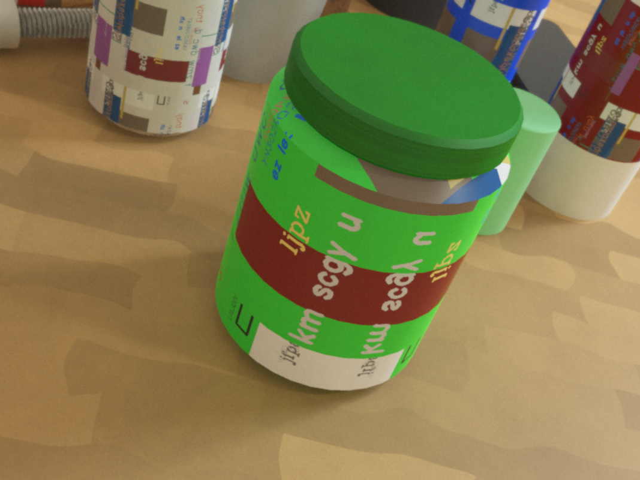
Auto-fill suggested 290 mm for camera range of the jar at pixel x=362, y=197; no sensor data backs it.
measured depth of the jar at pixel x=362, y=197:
239 mm
